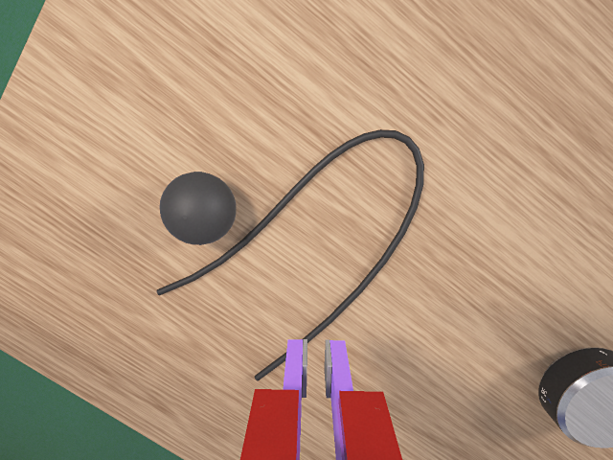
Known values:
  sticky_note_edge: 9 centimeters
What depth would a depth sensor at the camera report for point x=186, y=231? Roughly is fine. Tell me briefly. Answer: 24 centimeters, roughly.
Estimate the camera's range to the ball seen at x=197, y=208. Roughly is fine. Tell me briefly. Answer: Approximately 23 centimeters.
